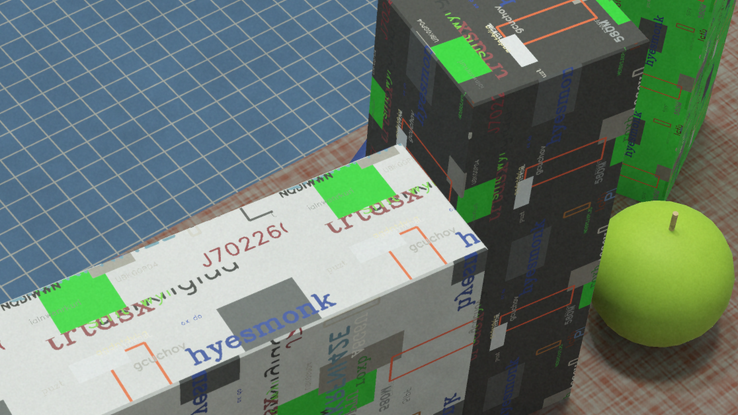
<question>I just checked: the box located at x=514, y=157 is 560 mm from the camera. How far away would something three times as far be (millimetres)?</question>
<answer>1680 millimetres</answer>
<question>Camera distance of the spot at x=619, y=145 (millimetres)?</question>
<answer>585 millimetres</answer>
